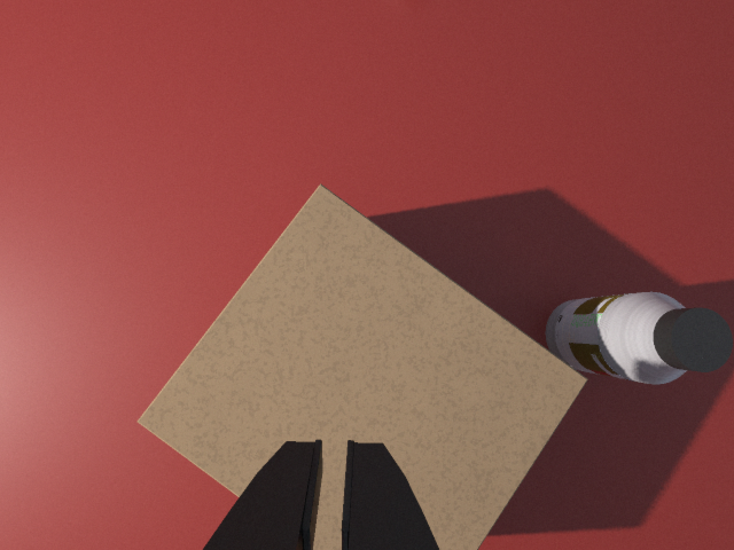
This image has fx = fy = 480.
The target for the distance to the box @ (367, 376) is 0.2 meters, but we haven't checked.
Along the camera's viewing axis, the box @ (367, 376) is 0.23 meters out.
